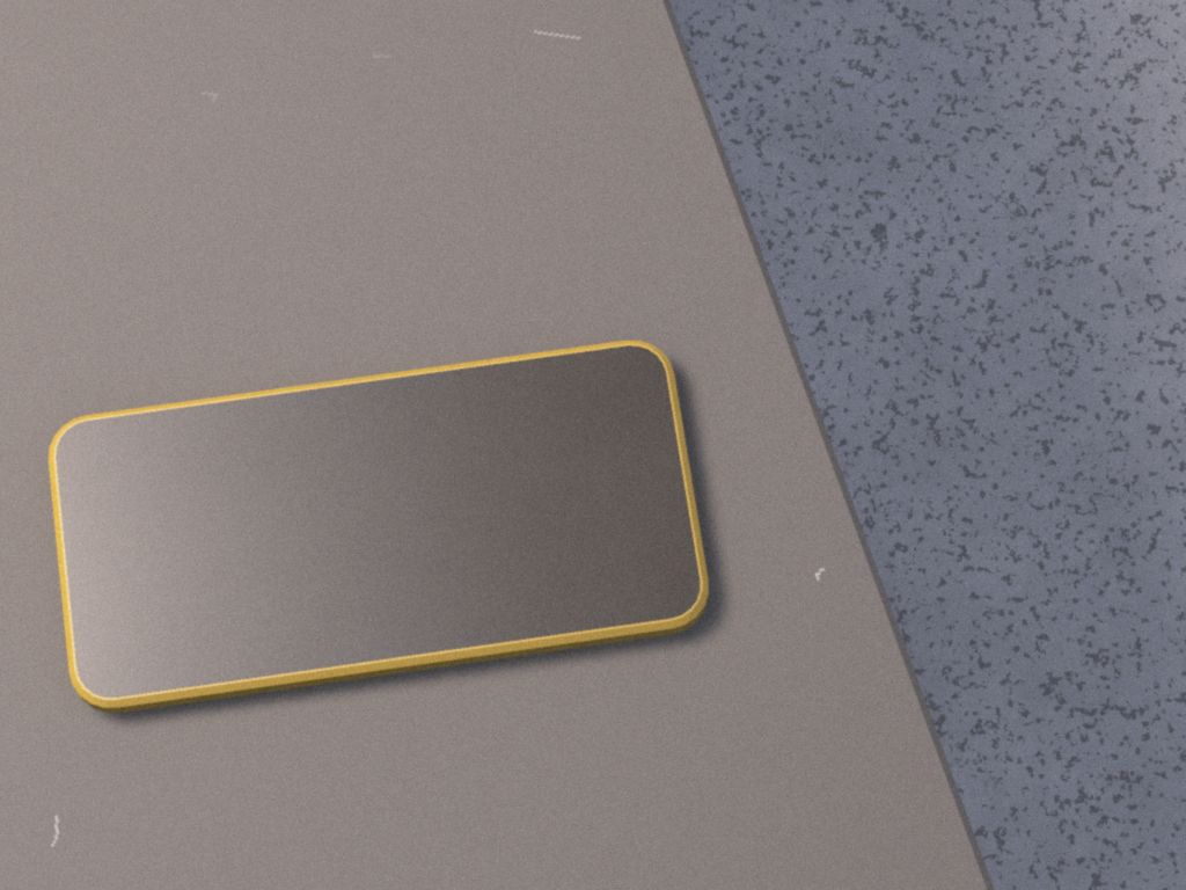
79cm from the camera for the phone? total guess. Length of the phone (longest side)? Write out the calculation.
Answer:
Distance ≈ 79.8 cm
Edges: (59, 570), (691, 480)
Size in pixels = sqrt((691 - 59)^2 + (570 - 480)^2) = 638 px
Focal length ≈ 3340 px
Actual size = distance * size in pixels / focal length = 79.8 * 638 / 3340 = 15.2 cm
